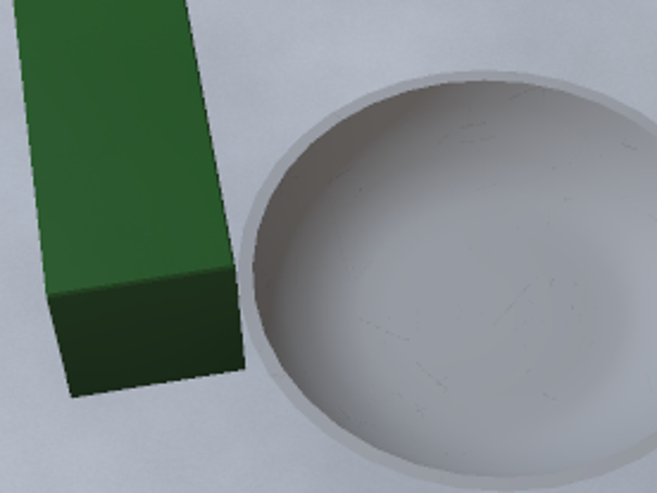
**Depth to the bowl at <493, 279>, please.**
Roughly 40.3cm

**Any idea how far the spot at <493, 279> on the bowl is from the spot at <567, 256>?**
Roughly 1.7cm

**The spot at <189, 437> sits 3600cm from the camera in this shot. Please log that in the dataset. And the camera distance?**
About 38.6cm, going by the photo. Is 3600cm a typo?

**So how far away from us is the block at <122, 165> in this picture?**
Roughly 37.9cm

